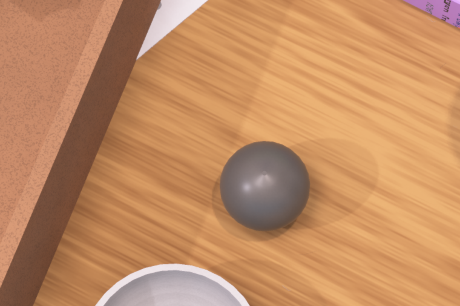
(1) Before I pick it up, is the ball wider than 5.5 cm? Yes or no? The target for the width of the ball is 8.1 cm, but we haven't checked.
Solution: no
